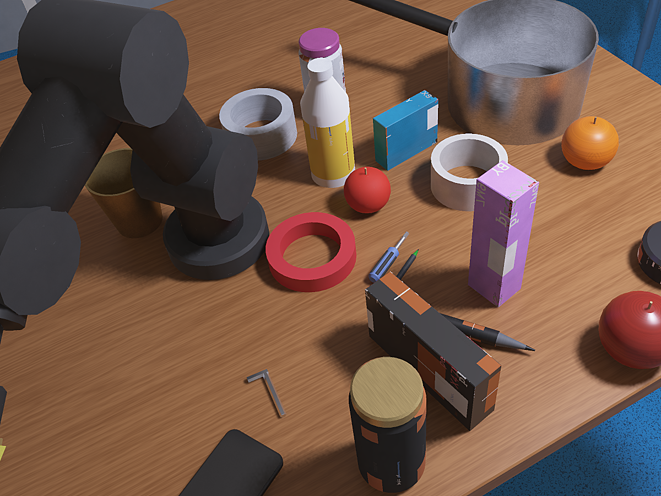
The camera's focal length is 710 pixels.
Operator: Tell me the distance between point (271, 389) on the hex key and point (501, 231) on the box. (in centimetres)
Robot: 29.6cm
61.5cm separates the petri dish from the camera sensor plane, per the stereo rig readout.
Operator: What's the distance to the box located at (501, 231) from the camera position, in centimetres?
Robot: 73.1cm
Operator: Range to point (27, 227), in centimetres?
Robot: 61.1cm
